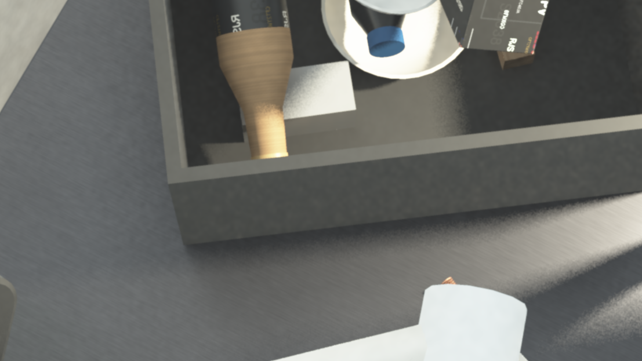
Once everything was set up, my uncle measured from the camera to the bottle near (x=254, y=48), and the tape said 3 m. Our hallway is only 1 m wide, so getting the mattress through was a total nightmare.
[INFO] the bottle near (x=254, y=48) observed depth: 3 m
